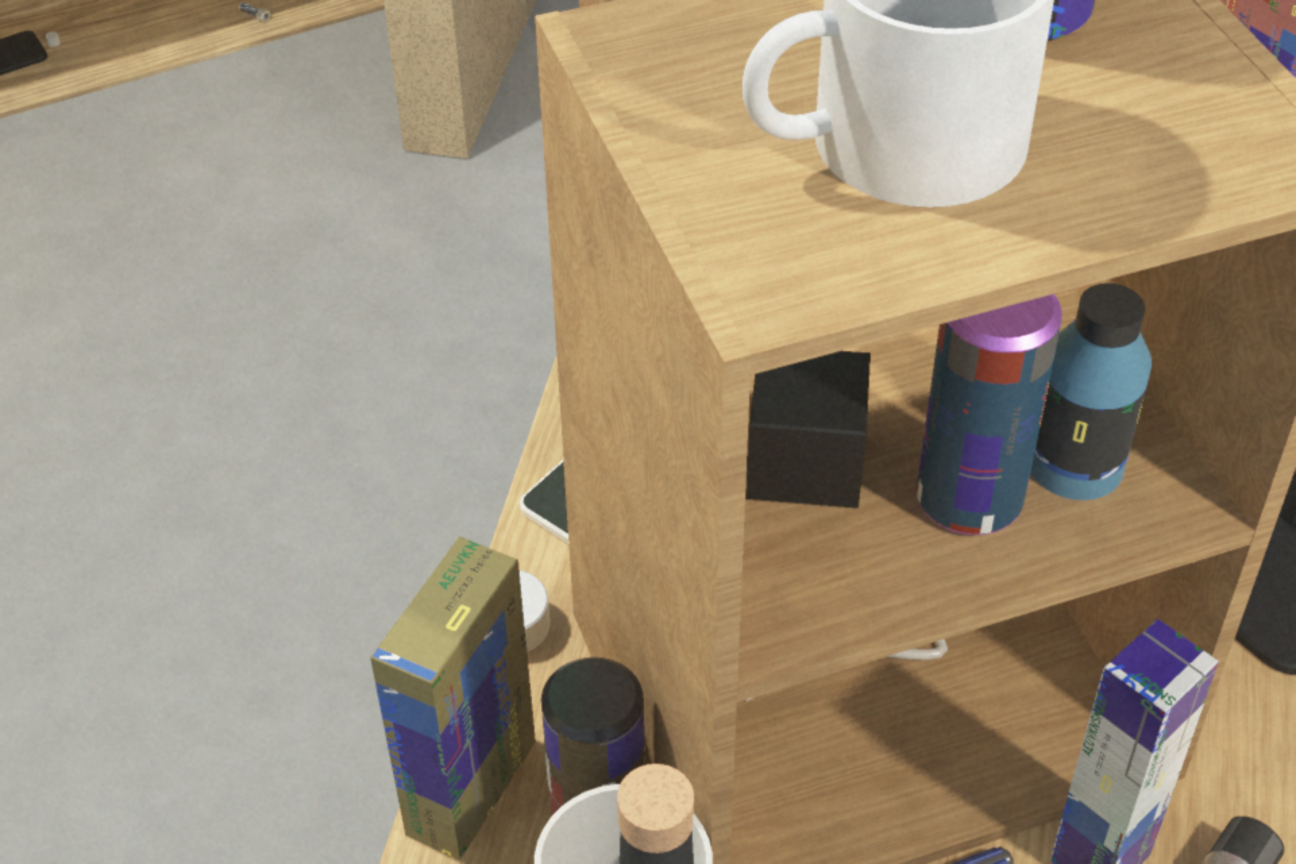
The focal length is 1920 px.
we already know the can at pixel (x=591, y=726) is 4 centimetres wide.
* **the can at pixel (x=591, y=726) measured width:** 4 centimetres
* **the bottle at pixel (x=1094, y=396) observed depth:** 70 centimetres
